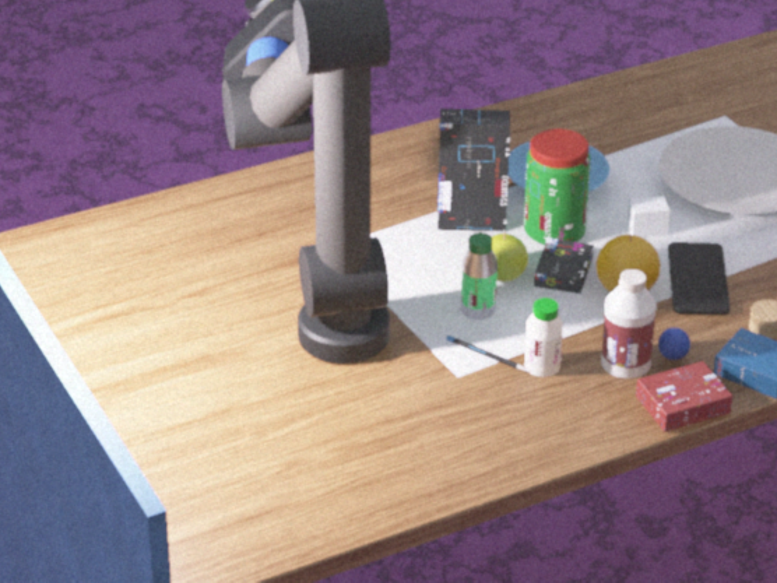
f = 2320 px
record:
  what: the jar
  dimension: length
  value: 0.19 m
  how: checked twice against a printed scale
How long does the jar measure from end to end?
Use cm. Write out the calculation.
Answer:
Actual span ≈ 19.0 cm (given)
There's nothing to calculate: the length is 19.0 cm.
